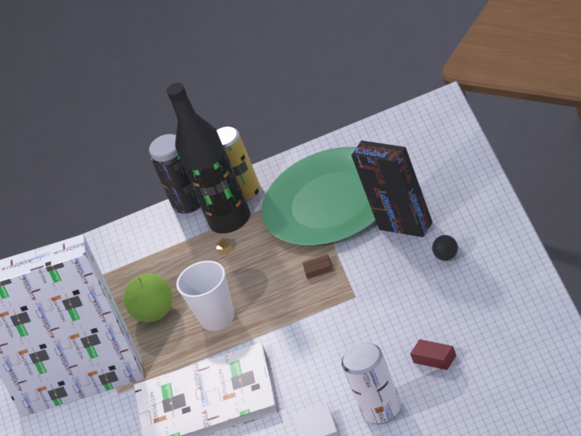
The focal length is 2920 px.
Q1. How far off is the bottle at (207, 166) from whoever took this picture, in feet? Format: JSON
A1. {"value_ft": 16.2}

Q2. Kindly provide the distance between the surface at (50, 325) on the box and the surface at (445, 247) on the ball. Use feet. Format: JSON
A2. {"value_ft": 2.2}

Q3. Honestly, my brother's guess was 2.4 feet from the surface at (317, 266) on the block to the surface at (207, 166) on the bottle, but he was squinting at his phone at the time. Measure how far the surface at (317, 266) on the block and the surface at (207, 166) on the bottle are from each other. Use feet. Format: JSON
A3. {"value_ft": 0.8}

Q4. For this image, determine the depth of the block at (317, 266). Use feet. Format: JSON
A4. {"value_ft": 16}

